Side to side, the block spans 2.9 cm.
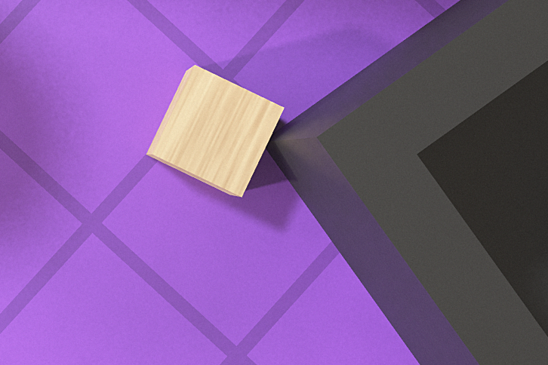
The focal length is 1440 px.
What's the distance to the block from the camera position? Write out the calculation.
Real size ≈ 2.9 cm (given)
Opposite edges: (168, 108), (262, 153)
Size in the image = √((262 - 168)² + (153 - 108)²) = 104 px
Depth = focal length × real size / size in the image = 1440 × 2.9 / 104 = 40.2 cm
